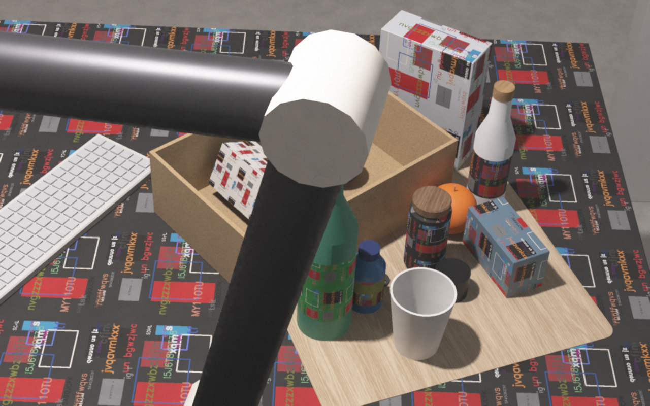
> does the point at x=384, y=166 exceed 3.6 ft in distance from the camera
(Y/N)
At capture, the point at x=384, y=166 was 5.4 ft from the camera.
Y
